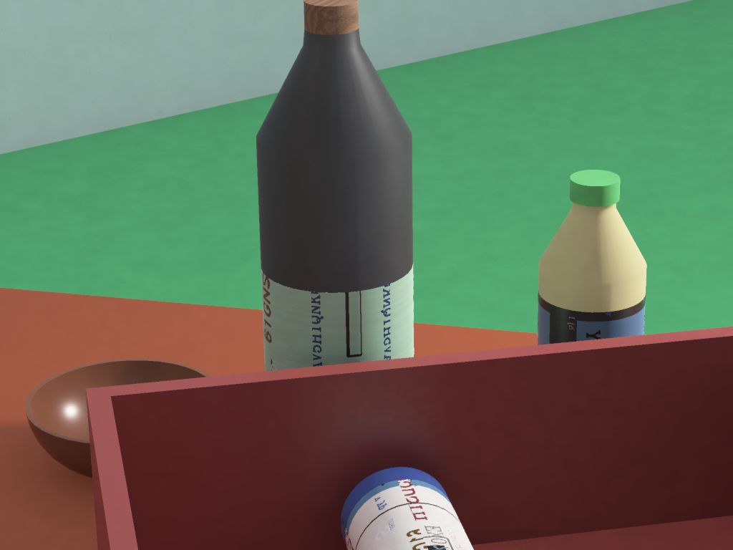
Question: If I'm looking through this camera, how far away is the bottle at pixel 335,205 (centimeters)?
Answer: about 110.4 cm

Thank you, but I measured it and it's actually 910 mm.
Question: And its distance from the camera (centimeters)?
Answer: 91 cm

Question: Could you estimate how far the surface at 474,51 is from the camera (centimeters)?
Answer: about 366.9 cm

